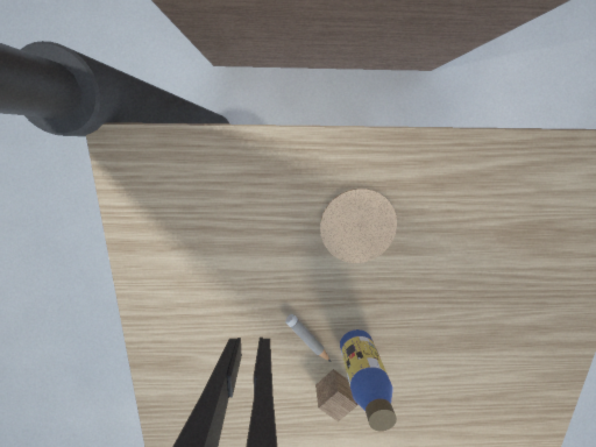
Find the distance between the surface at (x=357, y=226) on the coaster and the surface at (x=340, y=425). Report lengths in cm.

33.7 centimetres

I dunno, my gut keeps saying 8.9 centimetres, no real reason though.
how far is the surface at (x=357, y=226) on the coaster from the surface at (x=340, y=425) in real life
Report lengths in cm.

33.7 centimetres

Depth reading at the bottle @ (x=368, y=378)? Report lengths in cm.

32.1 centimetres

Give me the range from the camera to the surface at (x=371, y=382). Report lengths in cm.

31.7 centimetres

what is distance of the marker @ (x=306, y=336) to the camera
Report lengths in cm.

38.4 centimetres

